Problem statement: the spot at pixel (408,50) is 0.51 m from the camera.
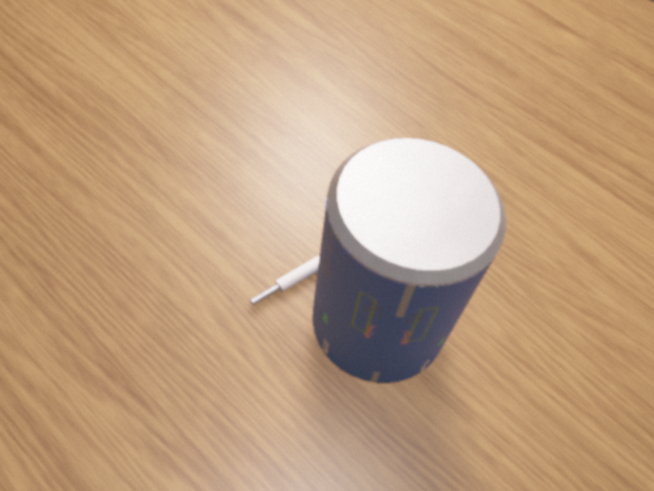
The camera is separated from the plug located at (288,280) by 0.364 m.
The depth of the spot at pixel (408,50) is 0.51 m.
